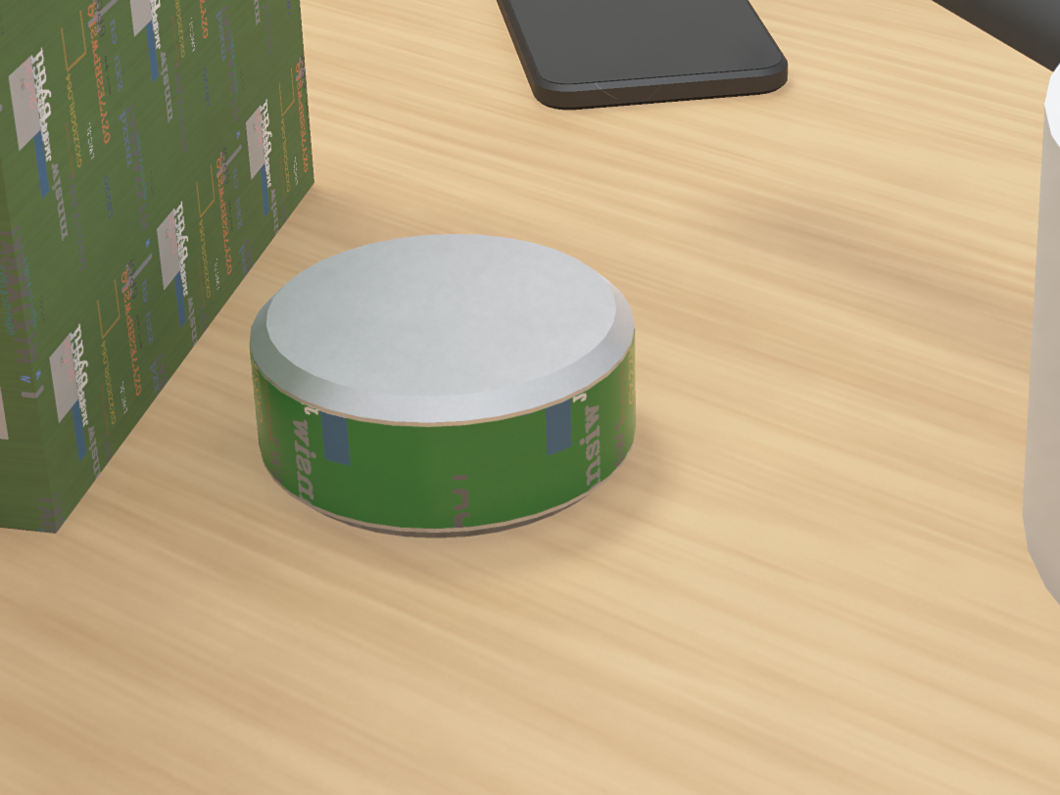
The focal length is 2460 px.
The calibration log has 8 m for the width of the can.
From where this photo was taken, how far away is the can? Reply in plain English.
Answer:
51 cm.
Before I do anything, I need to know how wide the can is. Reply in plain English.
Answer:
About 8 cm, going by the photo. Is 8 m a typo?
